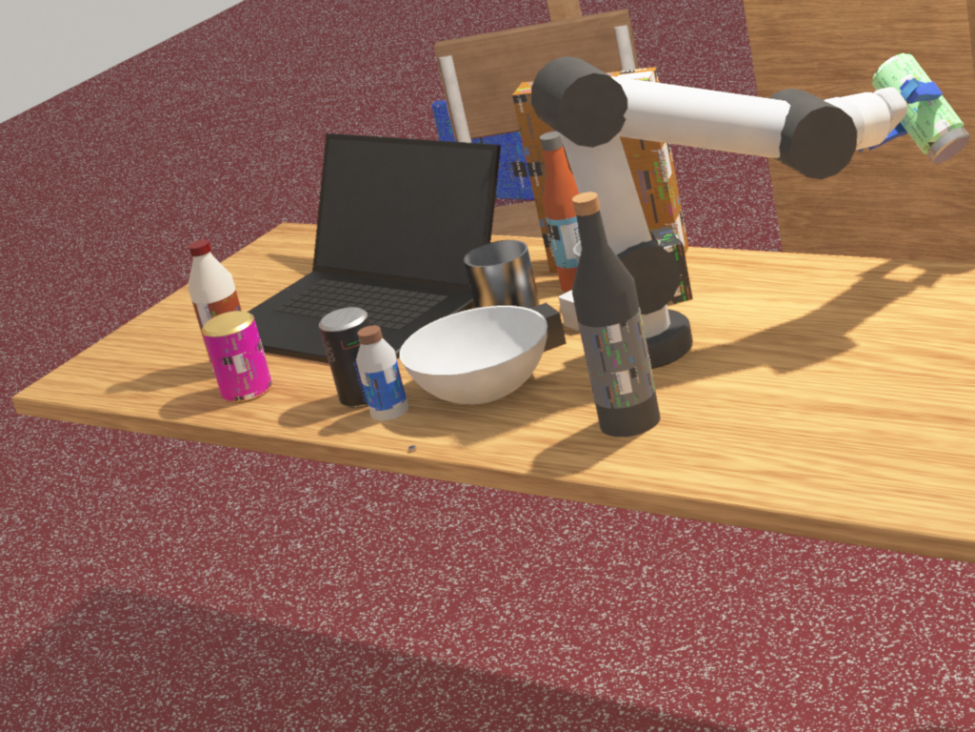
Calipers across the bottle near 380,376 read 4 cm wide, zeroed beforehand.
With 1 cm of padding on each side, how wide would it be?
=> 6 cm
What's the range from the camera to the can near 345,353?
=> 204 cm
